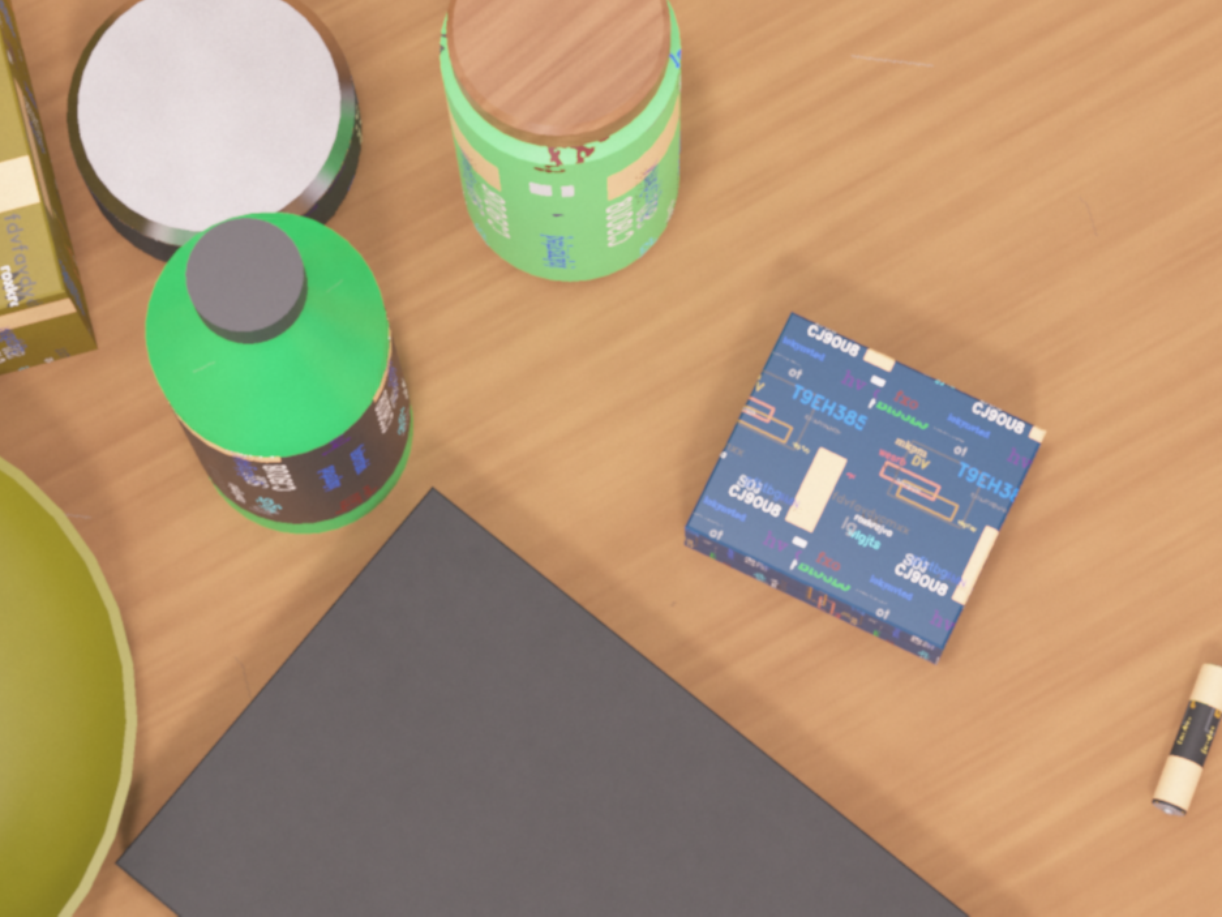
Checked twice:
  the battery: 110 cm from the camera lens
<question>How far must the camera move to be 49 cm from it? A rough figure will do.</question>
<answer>61 cm.</answer>
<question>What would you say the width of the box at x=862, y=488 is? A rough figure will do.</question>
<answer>8 cm.</answer>
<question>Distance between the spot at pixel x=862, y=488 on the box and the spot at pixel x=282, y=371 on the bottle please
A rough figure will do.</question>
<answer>19 cm.</answer>
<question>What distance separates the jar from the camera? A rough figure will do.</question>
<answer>101 cm.</answer>
